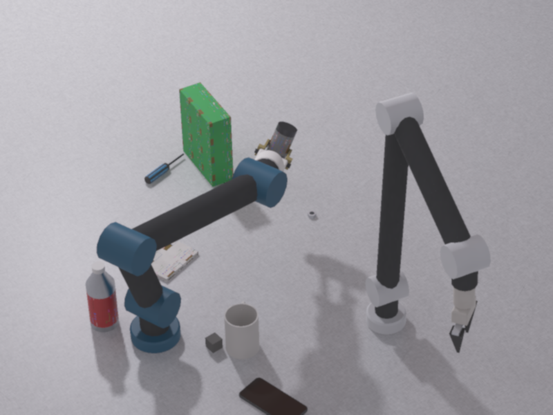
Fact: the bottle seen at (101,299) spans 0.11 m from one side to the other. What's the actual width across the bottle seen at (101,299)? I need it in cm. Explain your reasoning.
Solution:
Real span = 11.0 cm (from the question)
Answer: 11.0 cm
